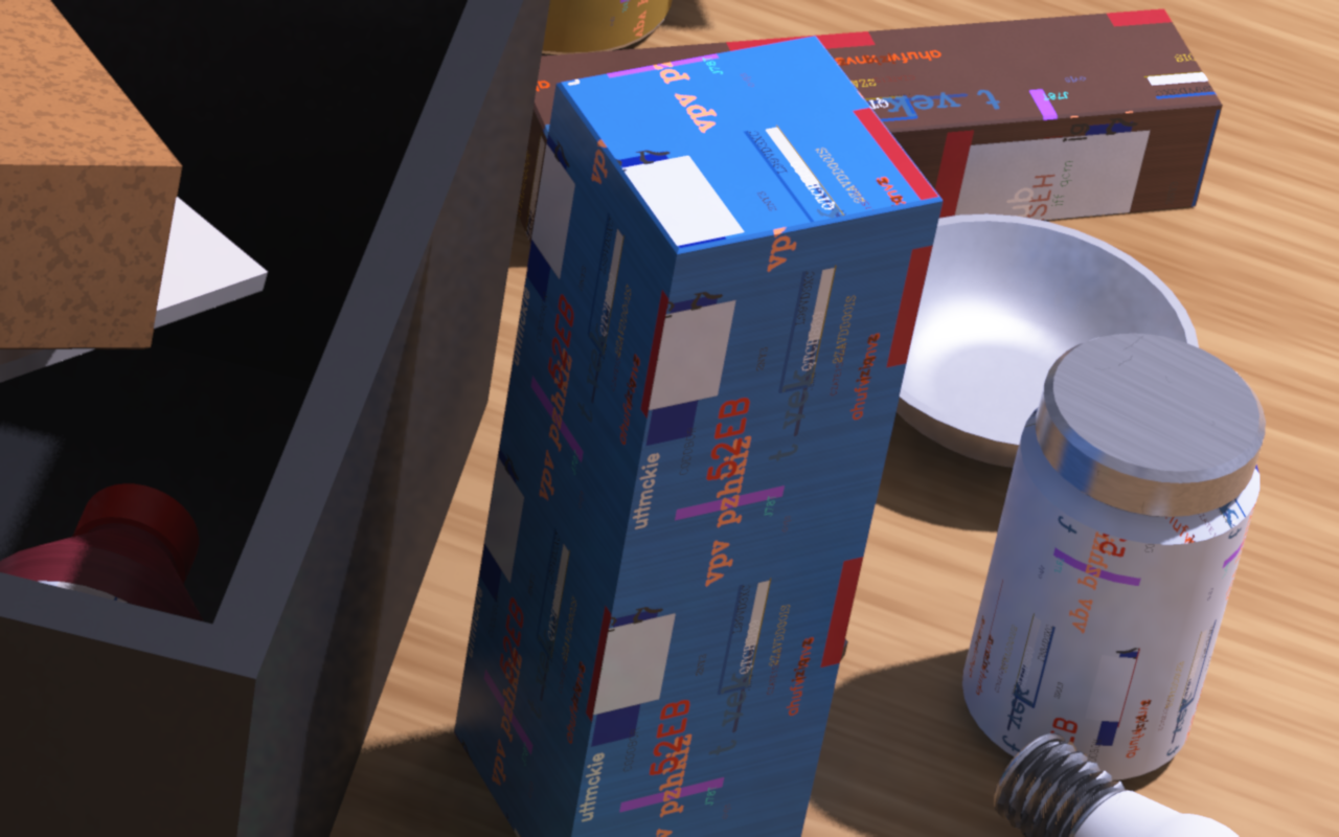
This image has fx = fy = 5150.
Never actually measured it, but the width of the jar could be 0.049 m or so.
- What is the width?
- 0.06 m
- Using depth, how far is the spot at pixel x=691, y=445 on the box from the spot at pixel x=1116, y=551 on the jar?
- 0.141 m
